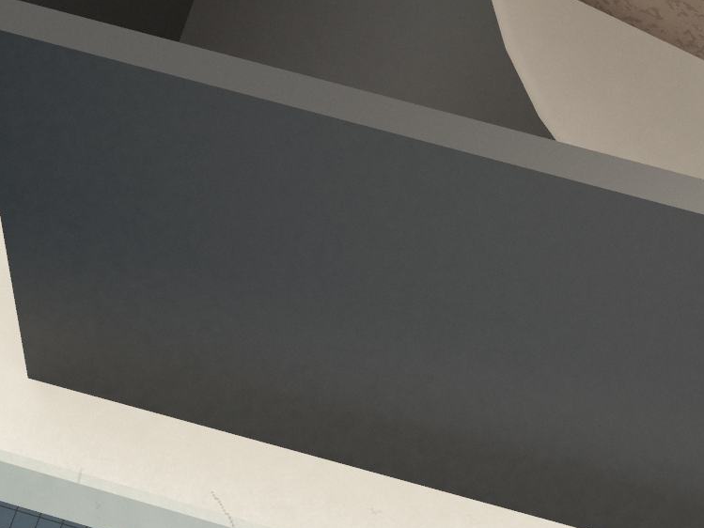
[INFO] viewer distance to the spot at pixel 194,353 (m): 0.855
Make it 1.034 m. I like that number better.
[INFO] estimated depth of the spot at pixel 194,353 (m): 0.855
